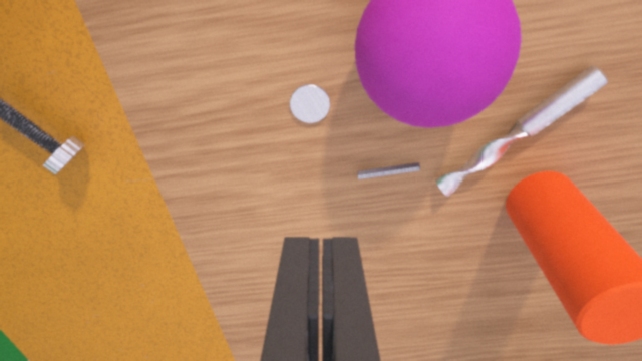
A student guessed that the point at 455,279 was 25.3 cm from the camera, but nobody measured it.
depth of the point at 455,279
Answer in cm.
25.2
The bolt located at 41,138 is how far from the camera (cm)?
19.1
